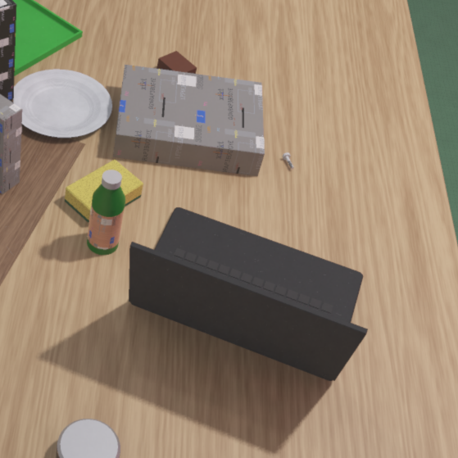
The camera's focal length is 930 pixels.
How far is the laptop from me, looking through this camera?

Around 127 cm.

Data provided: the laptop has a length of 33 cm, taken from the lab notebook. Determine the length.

You said it's 33 cm.

